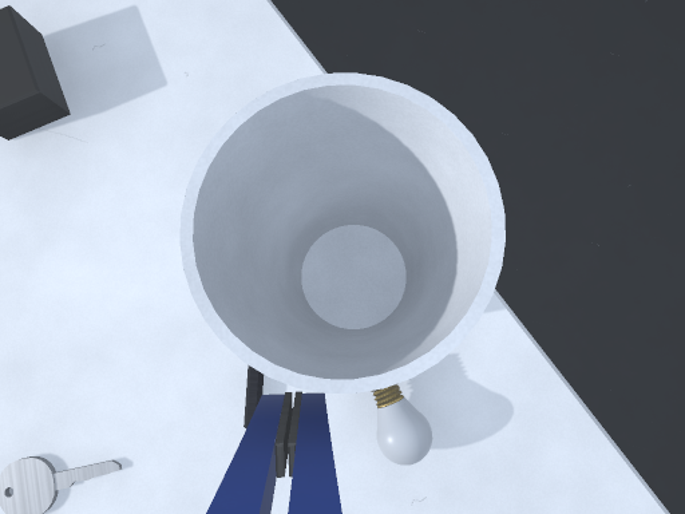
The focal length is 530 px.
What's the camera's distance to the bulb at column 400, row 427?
~202 mm
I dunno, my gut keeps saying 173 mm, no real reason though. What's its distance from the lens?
~202 mm
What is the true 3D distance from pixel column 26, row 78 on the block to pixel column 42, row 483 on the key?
~171 mm
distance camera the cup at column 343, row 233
~231 mm
